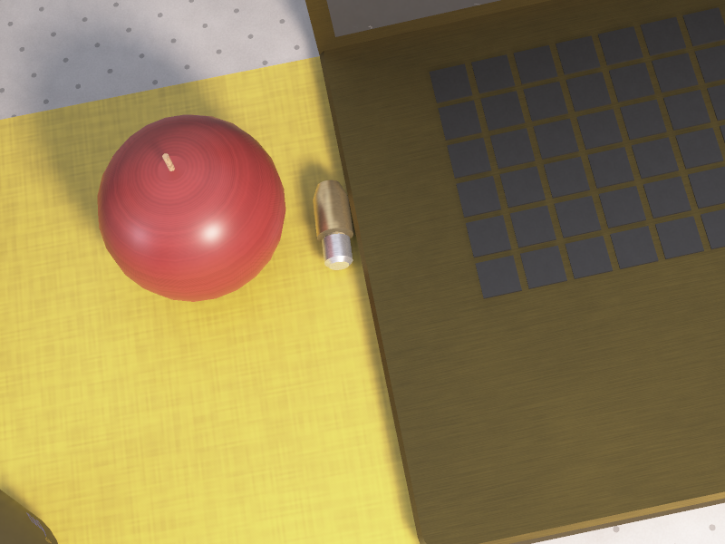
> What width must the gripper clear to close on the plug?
Looks like 1.5 cm.
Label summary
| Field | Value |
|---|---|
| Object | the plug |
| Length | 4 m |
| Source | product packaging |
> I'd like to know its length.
Roughly 4 cm. The 4 m figure must have the wrong number or unit.
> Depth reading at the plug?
That's 60.8 cm.
